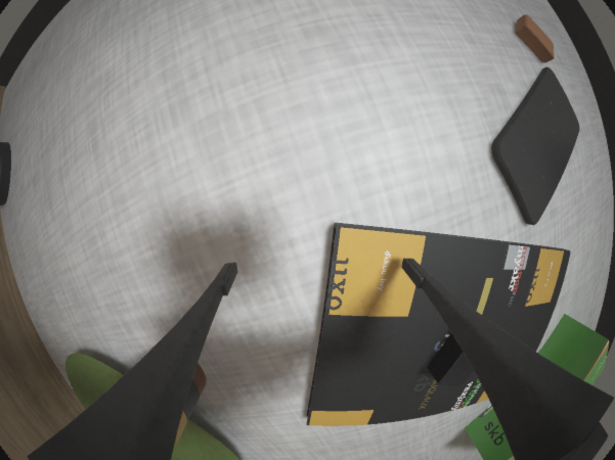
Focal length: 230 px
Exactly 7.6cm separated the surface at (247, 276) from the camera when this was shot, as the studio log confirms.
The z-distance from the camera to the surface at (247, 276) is 7.6cm.
